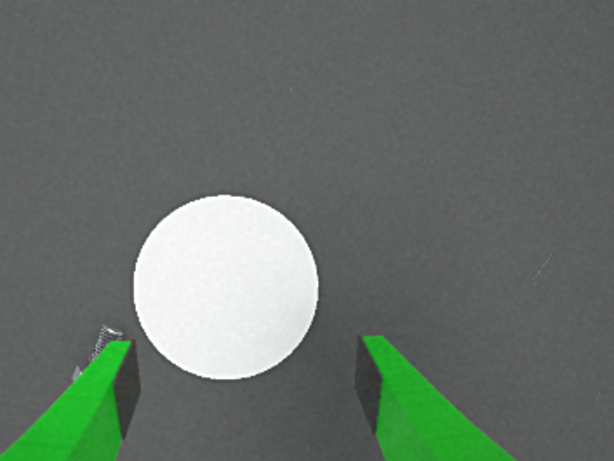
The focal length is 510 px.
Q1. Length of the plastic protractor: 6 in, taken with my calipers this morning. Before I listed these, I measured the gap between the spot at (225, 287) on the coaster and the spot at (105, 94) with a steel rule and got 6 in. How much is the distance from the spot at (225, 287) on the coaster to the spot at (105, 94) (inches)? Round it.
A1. 6 in

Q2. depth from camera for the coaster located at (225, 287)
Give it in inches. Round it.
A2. 12 in

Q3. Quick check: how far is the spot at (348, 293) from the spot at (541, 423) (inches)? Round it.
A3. 7 in

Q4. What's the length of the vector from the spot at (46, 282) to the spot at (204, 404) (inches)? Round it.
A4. 5 in

